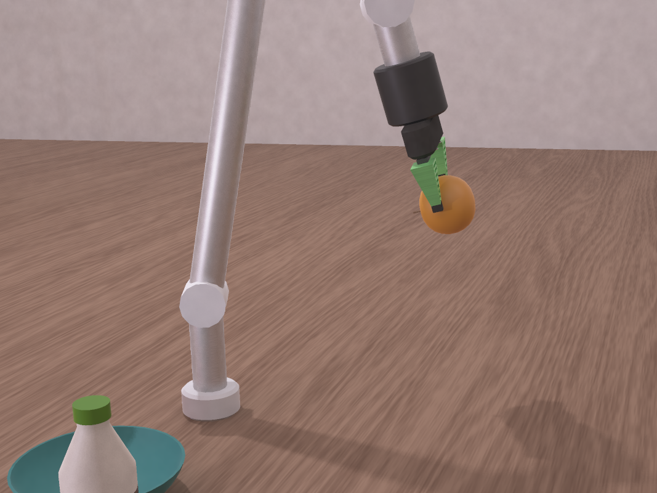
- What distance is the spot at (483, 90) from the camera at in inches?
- 143 inches
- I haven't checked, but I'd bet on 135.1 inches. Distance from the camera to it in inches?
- 143 inches
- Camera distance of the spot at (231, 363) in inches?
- 51.9 inches
